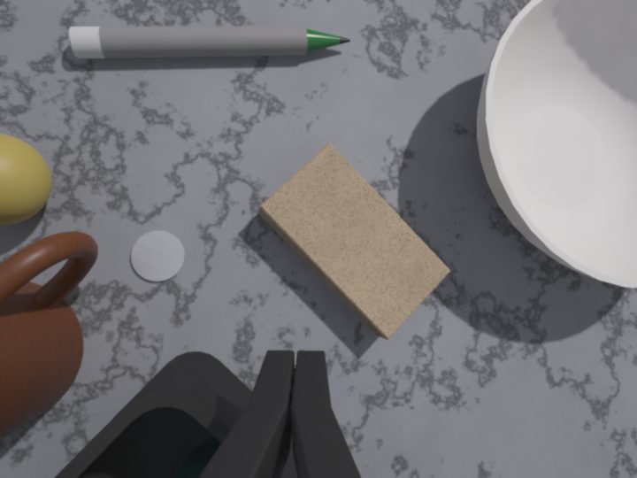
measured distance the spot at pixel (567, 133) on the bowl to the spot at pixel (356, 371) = 19.5 cm.
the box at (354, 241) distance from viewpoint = 19.9 cm.
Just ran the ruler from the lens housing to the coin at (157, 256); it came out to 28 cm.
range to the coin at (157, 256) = 28 cm.
